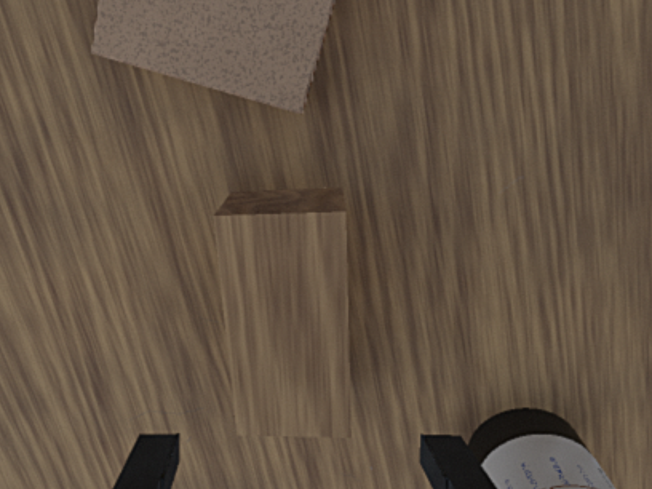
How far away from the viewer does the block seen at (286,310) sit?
Its depth is about 16.2 cm.
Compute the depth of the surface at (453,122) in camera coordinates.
Approximately 17 cm.
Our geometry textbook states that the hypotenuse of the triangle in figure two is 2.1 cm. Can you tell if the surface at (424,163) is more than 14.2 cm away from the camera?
Yep
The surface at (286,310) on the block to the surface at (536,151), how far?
10.5 cm
